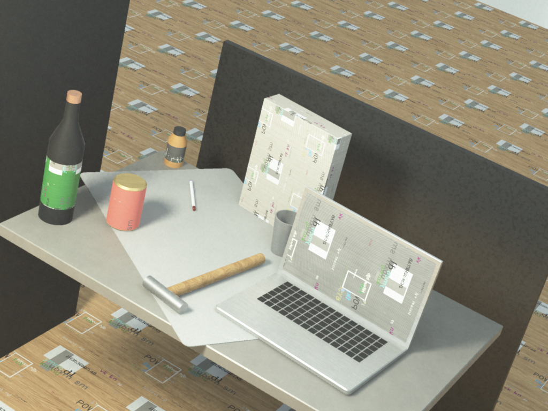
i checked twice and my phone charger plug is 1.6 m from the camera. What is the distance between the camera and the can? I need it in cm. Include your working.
Real span: about 12.7 cm
Edges: (120, 230), (132, 173)
Span in the image = sqrt((132 - 120)^2 + (230 - 173)^2) = 58 px
Focal length: about 1170 px
Distance from the camera = focal length * real span / span in the image = 1170 * 12.7 / 58 = 256.2 cm
